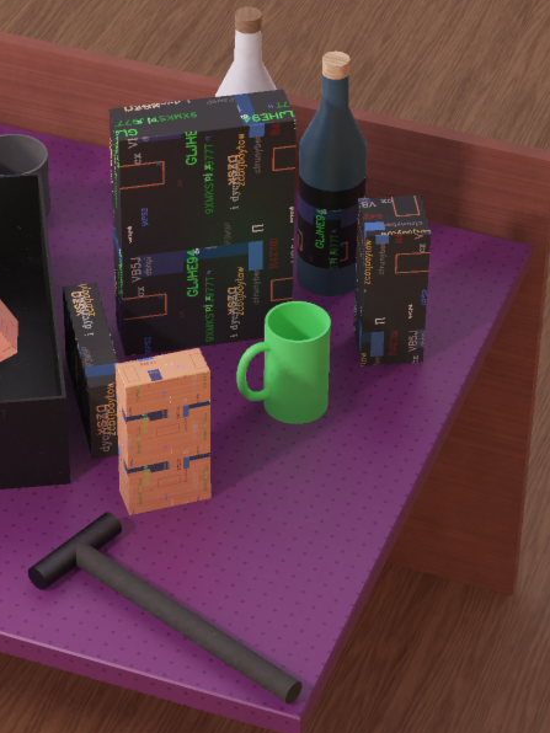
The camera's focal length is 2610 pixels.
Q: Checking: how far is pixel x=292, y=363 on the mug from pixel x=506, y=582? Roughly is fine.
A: 0.8 m.
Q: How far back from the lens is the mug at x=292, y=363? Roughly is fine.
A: 2.8 m.
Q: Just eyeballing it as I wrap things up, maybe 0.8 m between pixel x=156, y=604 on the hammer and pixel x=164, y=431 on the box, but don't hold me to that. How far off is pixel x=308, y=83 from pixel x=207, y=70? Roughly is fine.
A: 0.2 m.
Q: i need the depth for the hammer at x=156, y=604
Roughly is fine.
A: 2.6 m.
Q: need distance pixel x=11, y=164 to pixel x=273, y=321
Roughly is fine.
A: 0.5 m.
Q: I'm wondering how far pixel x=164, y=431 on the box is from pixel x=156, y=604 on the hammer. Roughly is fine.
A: 0.2 m.
